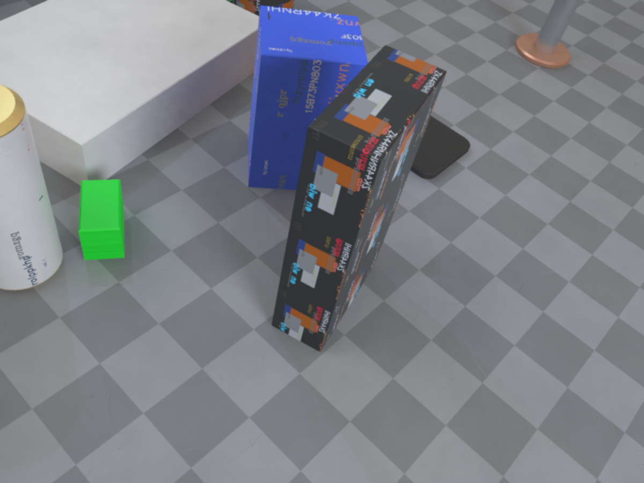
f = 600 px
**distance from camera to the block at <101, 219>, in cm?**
40.6 centimeters

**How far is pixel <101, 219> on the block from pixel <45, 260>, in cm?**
4.4 centimeters

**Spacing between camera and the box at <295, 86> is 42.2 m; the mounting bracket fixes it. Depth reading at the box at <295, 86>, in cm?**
It looks closer to 42.2 centimeters, so I'd double-check that 42.2 m.

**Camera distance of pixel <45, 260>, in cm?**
39 centimeters

